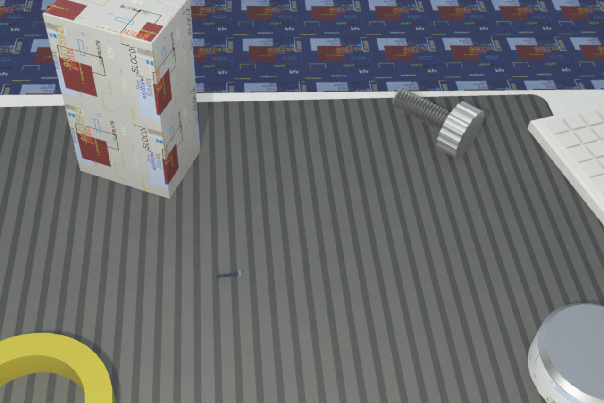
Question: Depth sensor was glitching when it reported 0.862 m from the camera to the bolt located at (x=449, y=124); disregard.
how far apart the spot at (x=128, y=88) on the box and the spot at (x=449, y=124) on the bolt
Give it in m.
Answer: About 0.28 m

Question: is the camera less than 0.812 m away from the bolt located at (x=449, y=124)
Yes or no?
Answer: Yes

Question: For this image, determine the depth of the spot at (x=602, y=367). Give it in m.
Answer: About 0.527 m

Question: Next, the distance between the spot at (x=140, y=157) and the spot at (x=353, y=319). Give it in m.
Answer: About 0.216 m

